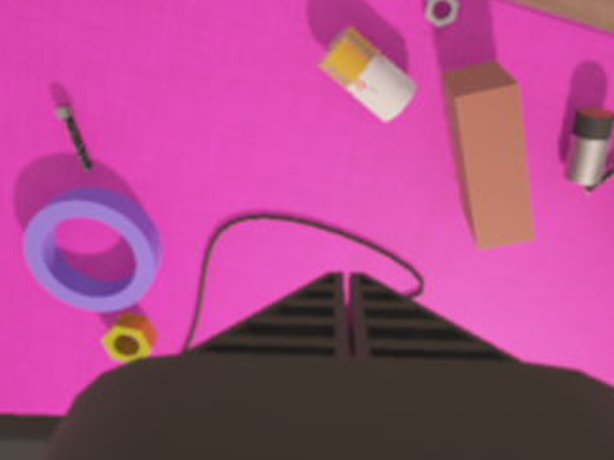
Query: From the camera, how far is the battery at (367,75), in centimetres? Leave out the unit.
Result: 37.4
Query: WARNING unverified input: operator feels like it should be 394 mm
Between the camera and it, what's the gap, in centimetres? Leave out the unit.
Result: 37.4
